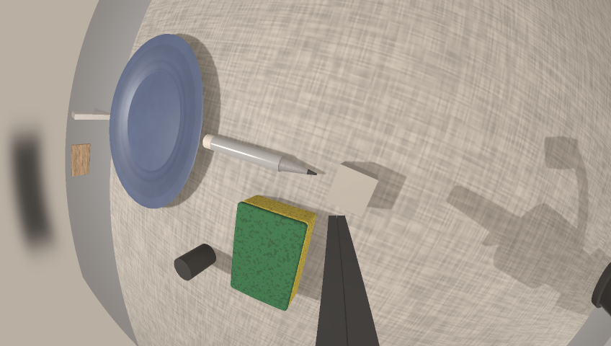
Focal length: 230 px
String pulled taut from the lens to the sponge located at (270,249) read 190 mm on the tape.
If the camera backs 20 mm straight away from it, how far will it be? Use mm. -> Going by the figure you gave, it's 210 mm.
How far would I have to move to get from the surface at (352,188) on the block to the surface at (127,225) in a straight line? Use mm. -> In the real scene, the surface at (352,188) on the block and the surface at (127,225) are separated by 411 mm, point to point.
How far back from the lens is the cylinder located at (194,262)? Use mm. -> Measured from the camera, the cylinder located at (194,262) is 222 mm away.
